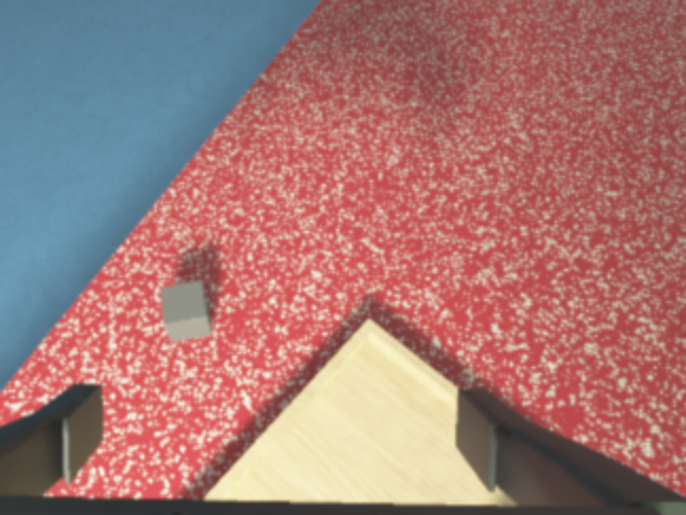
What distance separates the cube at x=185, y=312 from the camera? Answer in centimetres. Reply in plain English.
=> Its depth is about 28cm.
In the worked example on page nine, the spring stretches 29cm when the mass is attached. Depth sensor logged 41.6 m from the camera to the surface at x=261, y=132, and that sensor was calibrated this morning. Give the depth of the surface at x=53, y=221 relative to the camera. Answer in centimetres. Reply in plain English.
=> About 103.8cm.
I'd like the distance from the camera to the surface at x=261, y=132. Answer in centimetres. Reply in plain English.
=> About 41.6cm, going by the photo. Is 41.6 m a typo?
